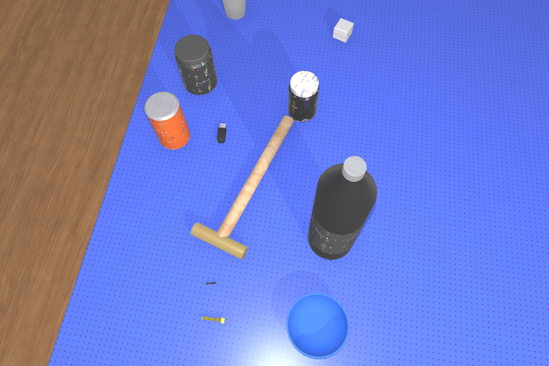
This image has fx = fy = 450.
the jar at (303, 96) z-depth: 34.9 inches
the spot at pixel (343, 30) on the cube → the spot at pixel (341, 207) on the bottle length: 22.2 inches
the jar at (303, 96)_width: 2.3 inches
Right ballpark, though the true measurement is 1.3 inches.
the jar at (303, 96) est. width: 1.3 inches
